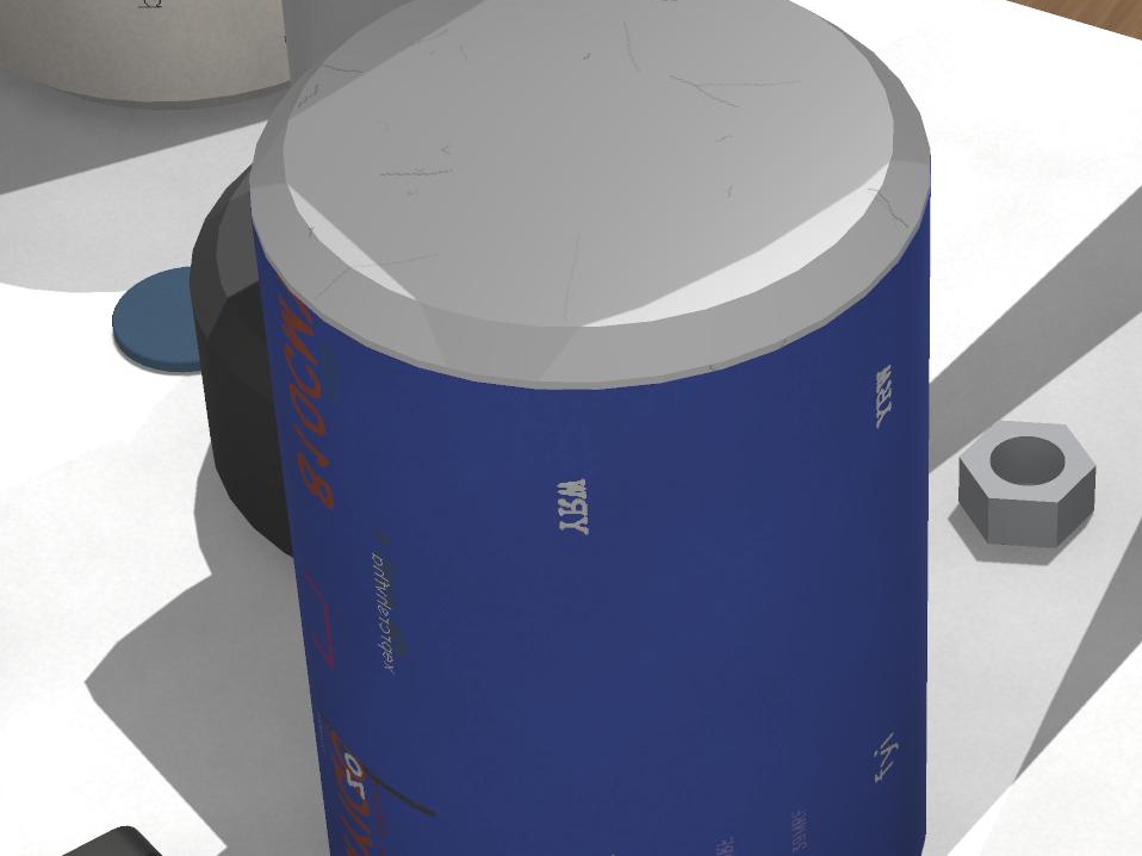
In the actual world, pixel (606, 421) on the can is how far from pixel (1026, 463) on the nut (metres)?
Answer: Around 0.15 meters, point to point.
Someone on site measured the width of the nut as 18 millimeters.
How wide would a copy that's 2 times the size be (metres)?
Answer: Going by the figure you gave, it's 0.036 meters.
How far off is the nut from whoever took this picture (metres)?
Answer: 0.567 meters.
